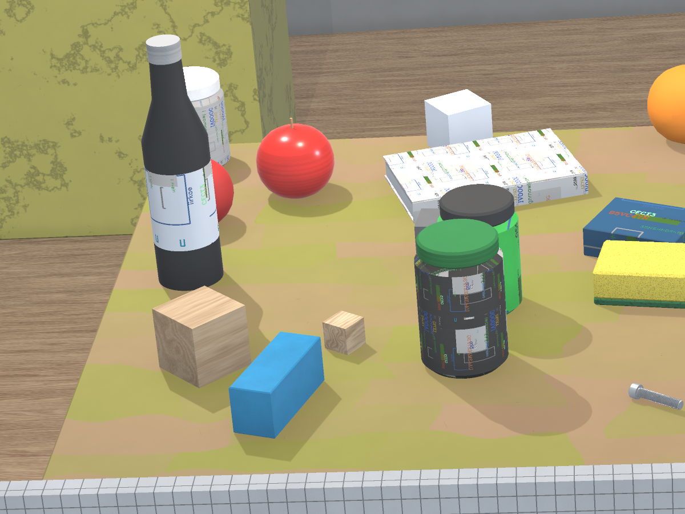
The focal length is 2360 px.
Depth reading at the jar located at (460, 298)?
1.92 m
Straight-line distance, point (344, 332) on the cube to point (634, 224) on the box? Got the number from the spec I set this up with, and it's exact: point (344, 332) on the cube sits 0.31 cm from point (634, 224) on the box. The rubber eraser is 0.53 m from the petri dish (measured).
That 0.31 cm doesn't fit this picture. I'd estimate 0.31 m.
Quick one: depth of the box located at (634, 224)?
2.13 m
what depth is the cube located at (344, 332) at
2 m
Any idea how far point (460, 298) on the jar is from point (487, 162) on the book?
0.4 m
